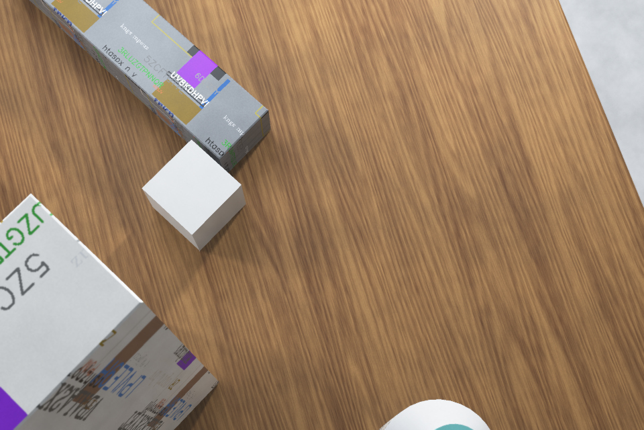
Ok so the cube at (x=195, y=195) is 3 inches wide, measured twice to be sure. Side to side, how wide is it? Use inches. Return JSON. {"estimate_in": 3}
